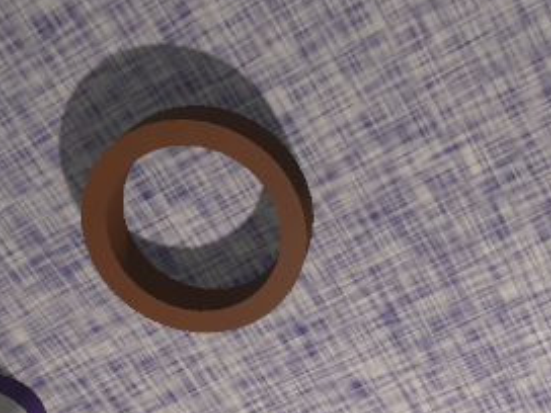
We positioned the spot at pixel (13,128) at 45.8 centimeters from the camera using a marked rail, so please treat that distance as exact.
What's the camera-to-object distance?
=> 45.8 centimeters.
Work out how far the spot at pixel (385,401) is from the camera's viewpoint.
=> About 47.5 centimeters.
